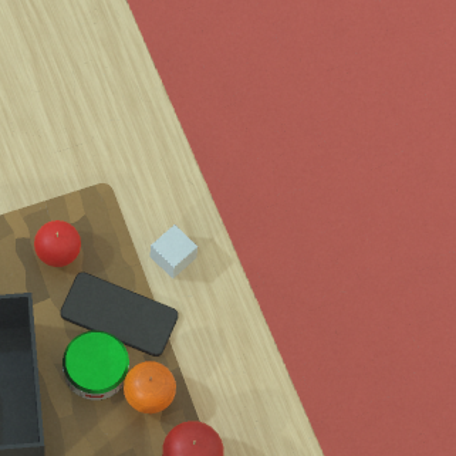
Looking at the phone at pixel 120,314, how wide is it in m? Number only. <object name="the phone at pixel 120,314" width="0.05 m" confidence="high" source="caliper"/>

0.05

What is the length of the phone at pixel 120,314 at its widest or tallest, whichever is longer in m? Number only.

0.12

